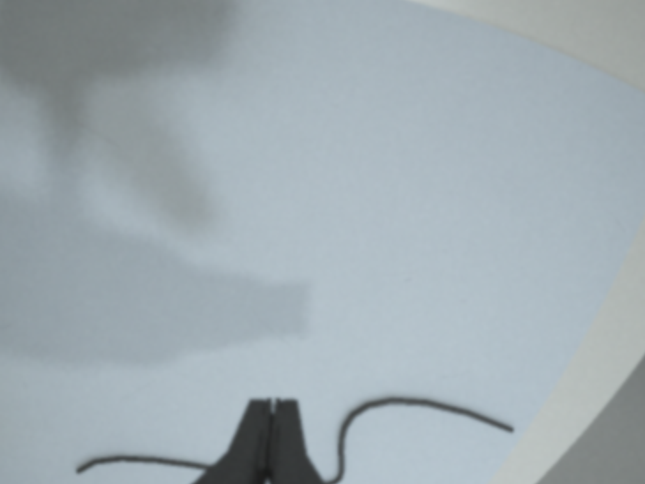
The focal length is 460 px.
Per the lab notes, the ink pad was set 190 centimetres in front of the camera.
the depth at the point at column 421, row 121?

Around 14.5 centimetres

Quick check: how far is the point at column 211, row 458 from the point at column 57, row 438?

Around 8.3 centimetres

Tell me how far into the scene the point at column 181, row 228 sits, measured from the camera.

Around 15.2 centimetres

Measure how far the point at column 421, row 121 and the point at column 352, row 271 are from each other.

Around 5.9 centimetres

